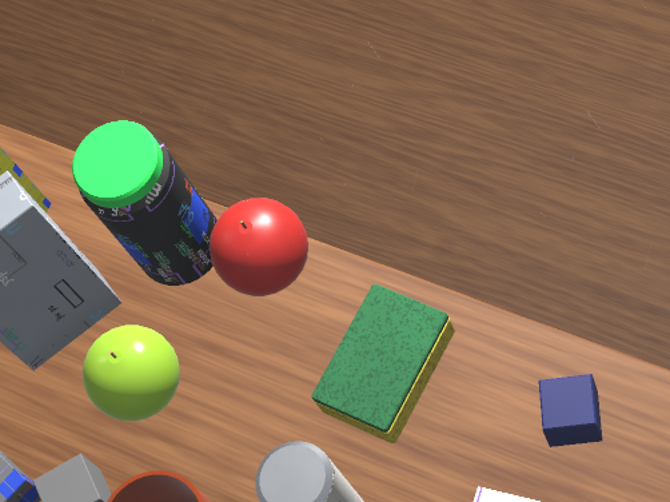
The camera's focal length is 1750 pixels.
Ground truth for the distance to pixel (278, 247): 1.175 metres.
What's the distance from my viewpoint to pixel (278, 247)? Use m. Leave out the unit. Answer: 1.175
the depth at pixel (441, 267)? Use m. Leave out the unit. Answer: 2.113
